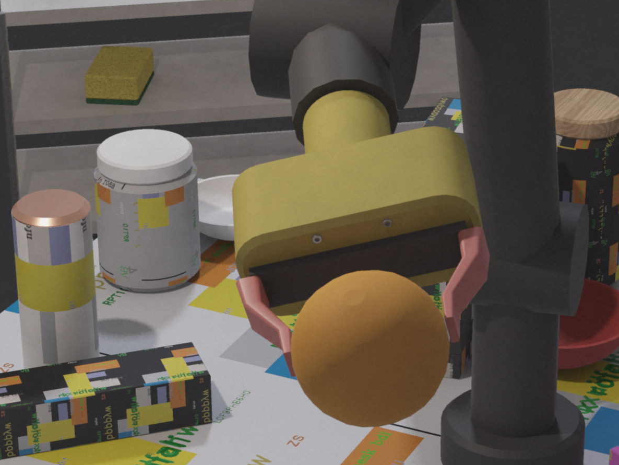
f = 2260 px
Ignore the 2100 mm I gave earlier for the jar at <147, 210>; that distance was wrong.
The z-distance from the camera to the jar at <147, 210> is 1656 mm.
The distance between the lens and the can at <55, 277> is 1517 mm.
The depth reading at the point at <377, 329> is 995 mm.
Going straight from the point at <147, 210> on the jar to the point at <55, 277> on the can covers 156 mm.
